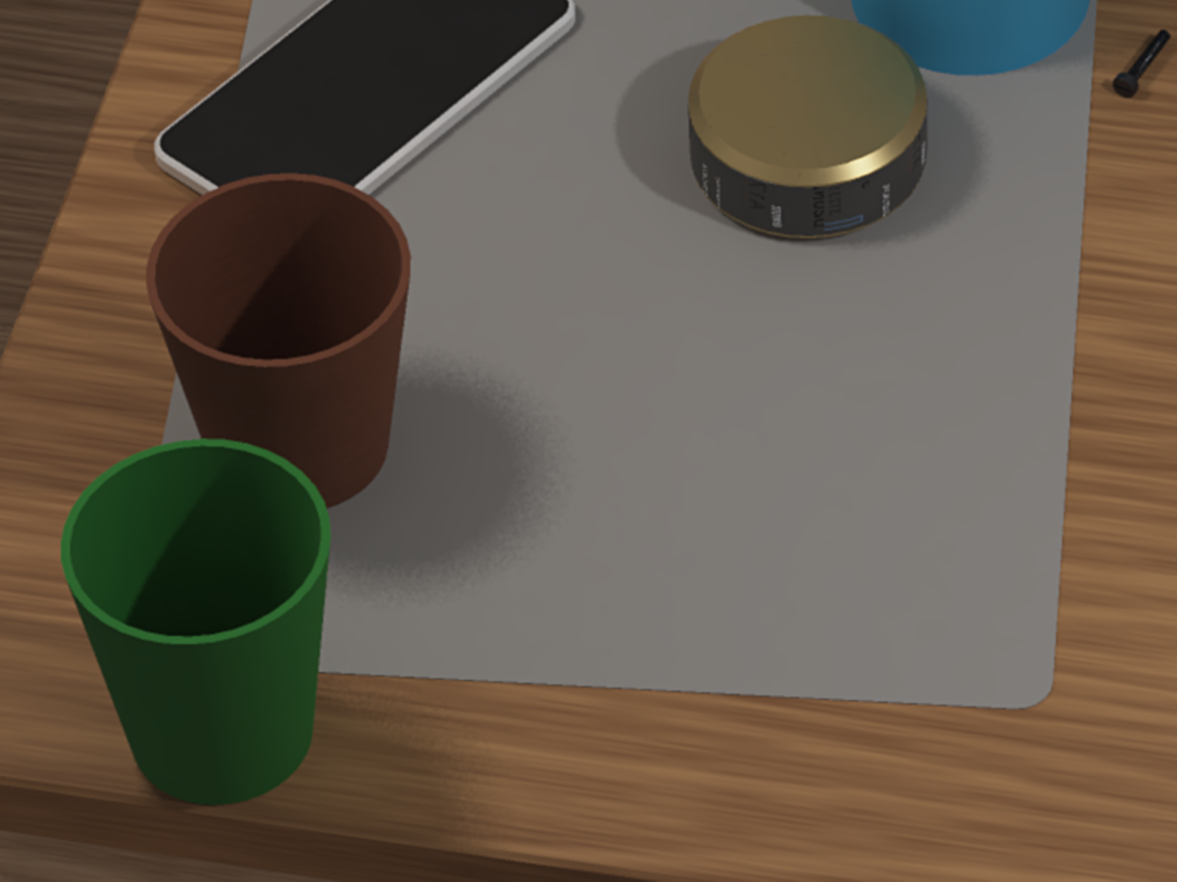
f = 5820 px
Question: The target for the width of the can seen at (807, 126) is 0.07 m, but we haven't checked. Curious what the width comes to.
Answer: Looks like 0.08 m.

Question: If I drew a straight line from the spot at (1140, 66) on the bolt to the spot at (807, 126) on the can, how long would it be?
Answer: About 0.14 m apart.

